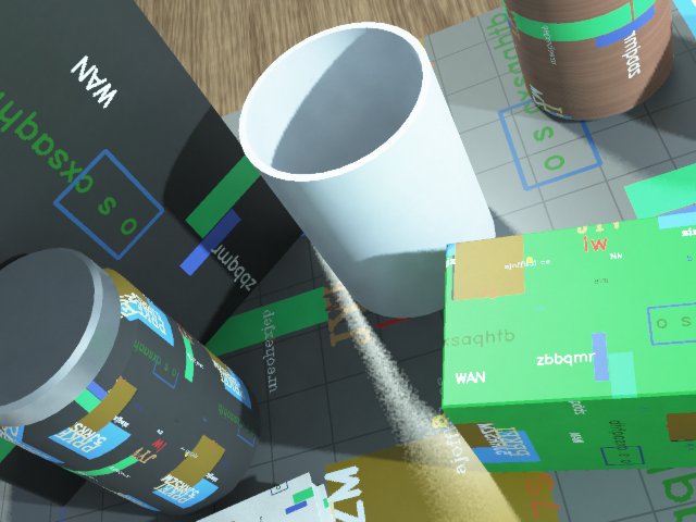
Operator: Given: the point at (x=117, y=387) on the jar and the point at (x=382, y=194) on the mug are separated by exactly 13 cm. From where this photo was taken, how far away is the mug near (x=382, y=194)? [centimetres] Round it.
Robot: about 33 cm
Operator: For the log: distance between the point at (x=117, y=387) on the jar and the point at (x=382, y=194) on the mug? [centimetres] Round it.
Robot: 13 cm
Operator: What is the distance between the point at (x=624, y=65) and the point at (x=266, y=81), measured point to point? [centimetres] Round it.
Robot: about 18 cm
